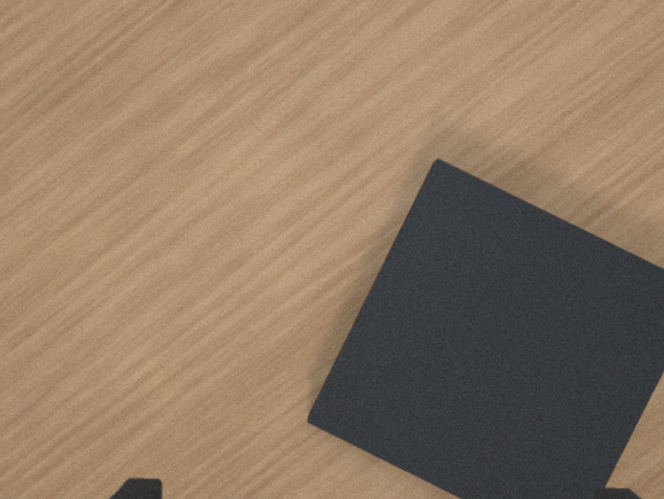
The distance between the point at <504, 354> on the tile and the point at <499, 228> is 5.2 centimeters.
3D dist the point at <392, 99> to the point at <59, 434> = 20.6 centimeters.
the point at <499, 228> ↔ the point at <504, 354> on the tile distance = 5.2 centimeters.
